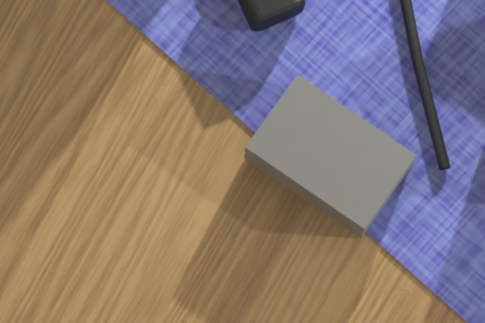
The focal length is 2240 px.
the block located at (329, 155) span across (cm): 5
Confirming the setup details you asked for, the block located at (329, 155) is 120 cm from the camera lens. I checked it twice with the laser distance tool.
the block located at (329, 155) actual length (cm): 8
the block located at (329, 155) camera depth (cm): 120
